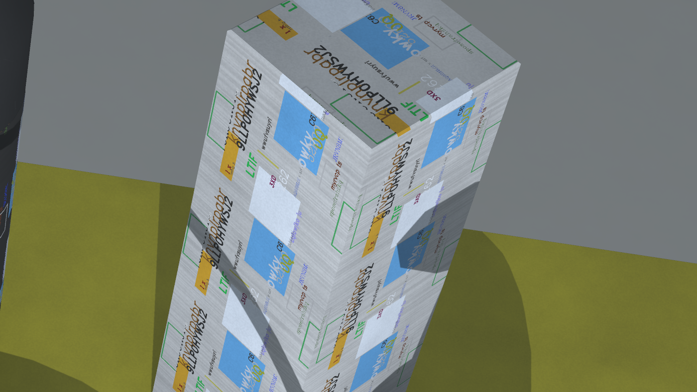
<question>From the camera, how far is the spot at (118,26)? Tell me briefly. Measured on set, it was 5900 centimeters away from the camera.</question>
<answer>That 5900 centimeters doesn't fit this picture. I'd estimate 196.9 centimeters.</answer>
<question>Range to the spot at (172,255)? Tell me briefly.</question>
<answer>Approximately 86.6 centimeters.</answer>
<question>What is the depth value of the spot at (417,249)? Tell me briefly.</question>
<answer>Looks like 72.5 centimeters.</answer>
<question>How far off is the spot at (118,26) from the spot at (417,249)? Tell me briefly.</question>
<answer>roughly 128.1 centimeters</answer>
